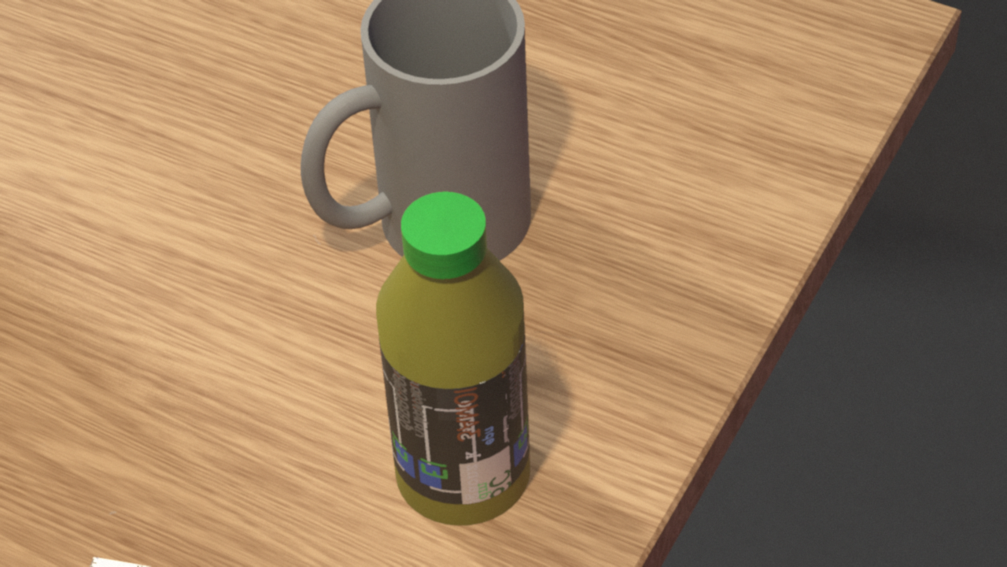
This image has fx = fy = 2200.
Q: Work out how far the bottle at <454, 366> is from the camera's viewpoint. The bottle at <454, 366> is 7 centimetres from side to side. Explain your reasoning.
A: Real span ≈ 7.0 cm (your figure)
Edge pixels: (381, 362), (525, 355)
Span in pixels = √((525 - 381)² + (362 - 355)²) = 144 px
Distance from the camera = focal length · real span / span in pixels = 2200 · 7.0 / 144 = 106.9 cm
